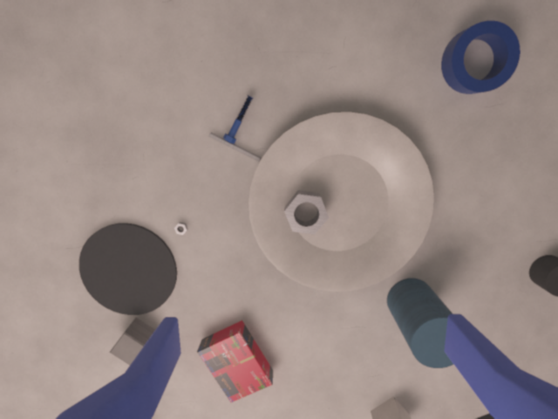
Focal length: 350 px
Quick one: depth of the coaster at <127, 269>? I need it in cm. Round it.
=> 32 cm
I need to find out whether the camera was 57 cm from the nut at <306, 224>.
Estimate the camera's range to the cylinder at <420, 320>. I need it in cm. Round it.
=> 26 cm
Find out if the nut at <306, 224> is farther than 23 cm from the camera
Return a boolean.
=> True
